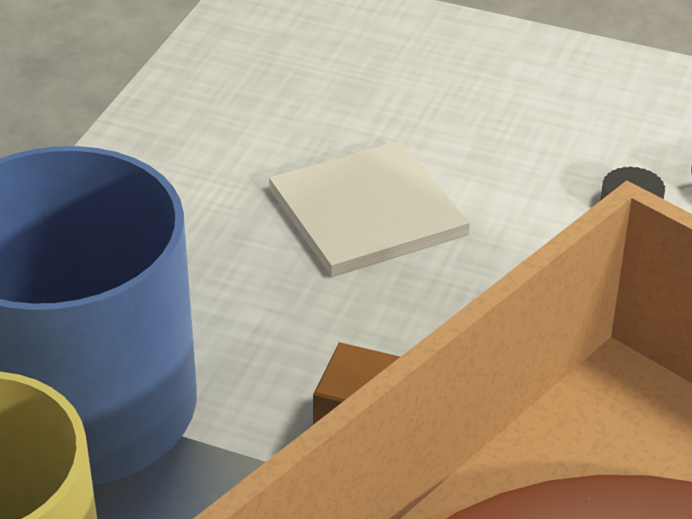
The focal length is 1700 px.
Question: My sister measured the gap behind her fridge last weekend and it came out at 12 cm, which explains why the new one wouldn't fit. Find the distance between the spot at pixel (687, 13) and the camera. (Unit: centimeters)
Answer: 226

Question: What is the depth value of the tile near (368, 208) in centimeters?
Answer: 74

